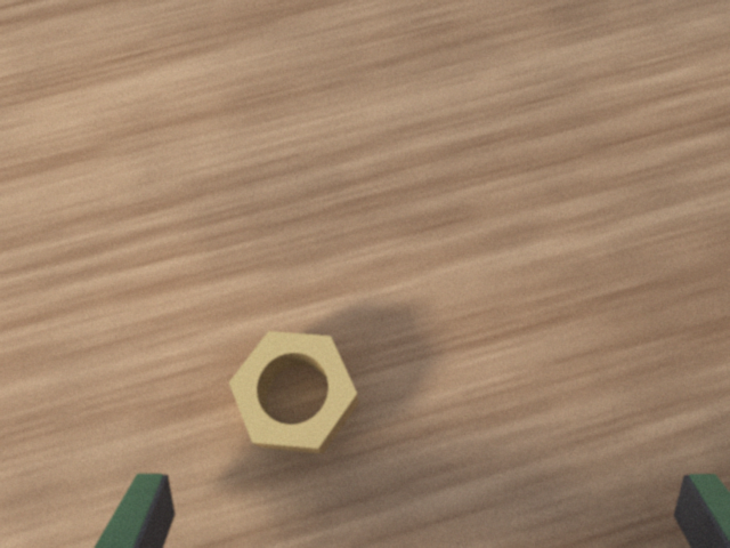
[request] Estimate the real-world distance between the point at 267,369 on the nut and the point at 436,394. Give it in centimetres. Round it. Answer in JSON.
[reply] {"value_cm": 4}
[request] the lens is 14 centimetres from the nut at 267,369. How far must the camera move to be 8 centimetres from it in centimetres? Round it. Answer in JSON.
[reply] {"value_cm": 6}
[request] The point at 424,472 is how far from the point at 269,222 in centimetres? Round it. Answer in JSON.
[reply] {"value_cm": 7}
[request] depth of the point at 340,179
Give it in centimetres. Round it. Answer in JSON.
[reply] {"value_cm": 17}
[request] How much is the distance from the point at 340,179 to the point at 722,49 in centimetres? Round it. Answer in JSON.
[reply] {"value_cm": 11}
